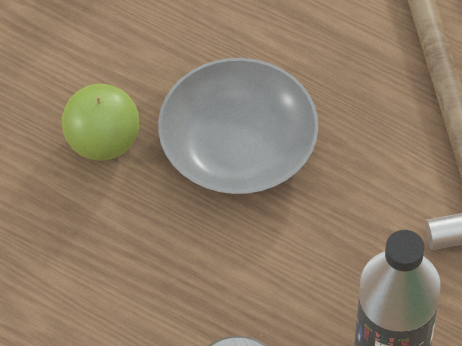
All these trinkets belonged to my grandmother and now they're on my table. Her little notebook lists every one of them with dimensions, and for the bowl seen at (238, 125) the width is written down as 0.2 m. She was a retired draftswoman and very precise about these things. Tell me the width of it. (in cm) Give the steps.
Actual size ≈ 20.0 cm, as given
There's nothing to calculate: the width is 20.0 cm.
